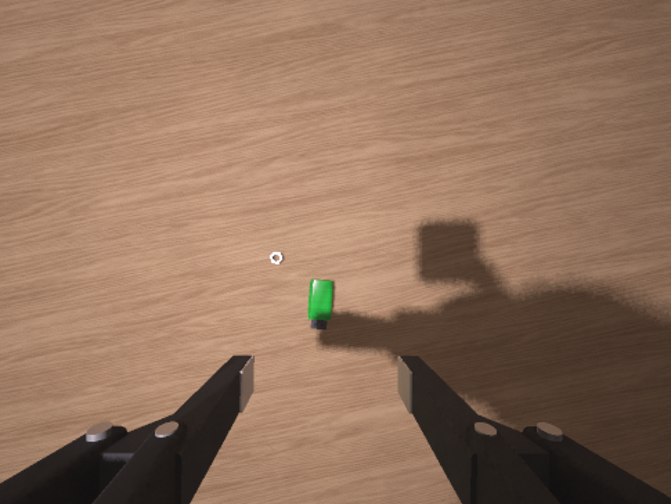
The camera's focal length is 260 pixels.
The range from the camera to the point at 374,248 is 9.4 inches.
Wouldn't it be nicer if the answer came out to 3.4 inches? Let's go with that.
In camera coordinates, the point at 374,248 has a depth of 9.4 inches.
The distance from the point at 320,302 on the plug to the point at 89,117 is 10.2 inches.
